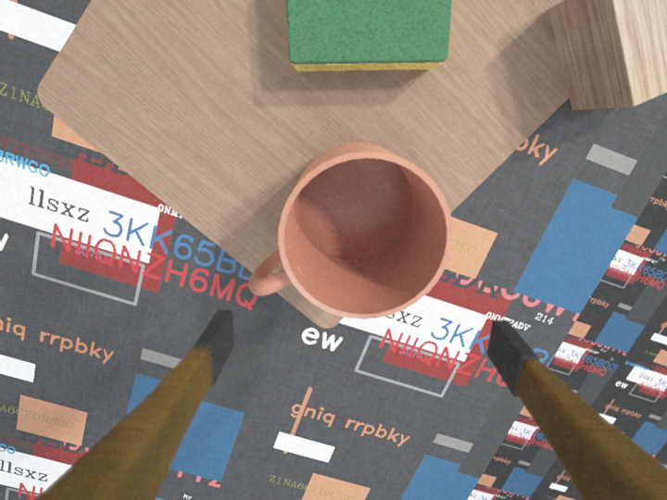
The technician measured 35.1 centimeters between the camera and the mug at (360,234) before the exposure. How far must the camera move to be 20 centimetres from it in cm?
15.1

